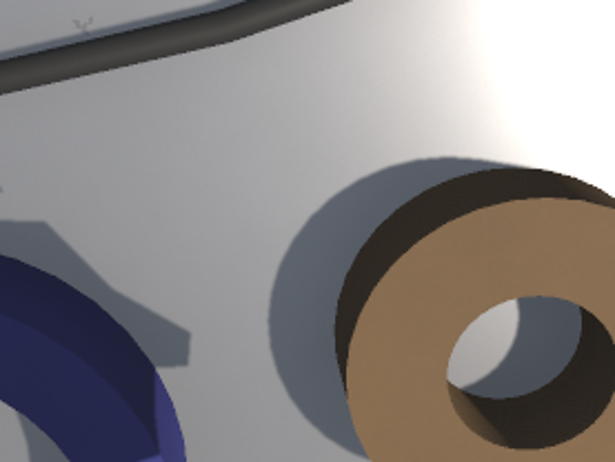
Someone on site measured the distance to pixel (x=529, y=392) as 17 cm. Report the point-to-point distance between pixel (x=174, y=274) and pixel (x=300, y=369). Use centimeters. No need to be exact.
approximately 3 cm
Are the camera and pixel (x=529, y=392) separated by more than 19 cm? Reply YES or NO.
NO
